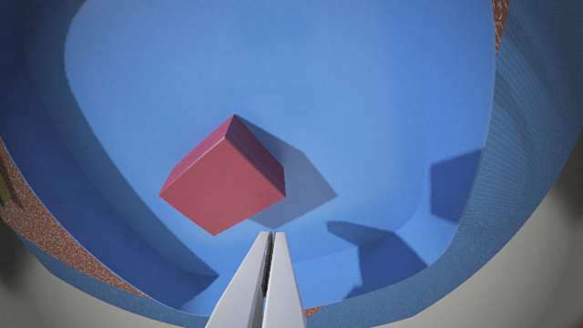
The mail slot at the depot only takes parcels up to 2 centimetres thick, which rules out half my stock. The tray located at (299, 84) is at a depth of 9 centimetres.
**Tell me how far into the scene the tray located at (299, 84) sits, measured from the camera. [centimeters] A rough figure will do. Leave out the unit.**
9

